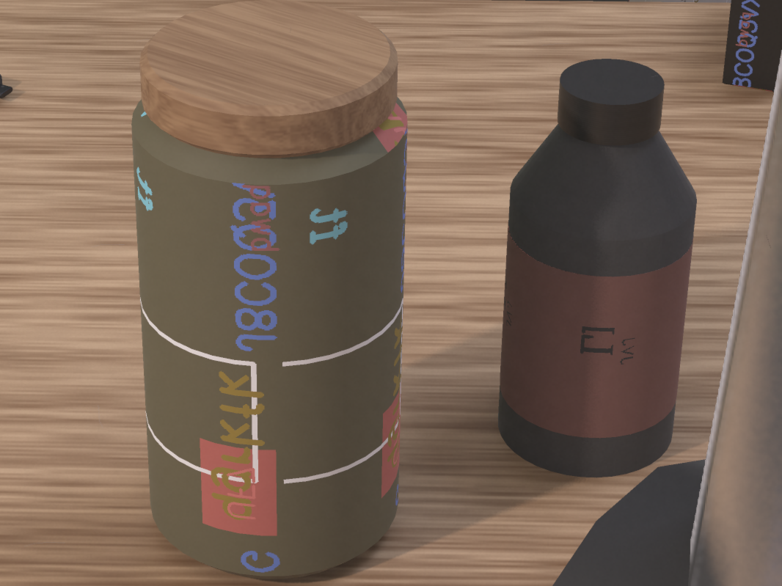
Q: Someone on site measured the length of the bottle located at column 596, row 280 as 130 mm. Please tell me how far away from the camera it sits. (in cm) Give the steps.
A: Real span: about 13.0 cm (from the question)
Edges: (585, 477), (611, 59)
Apparent span = sqrt((611 - 585)^2 + (477 - 59)^2) = 419 px
Focal length: about 2200 px
Depth = focal length * real span / apparent span = 2200 * 13.0 / 419 = 68.3 cm
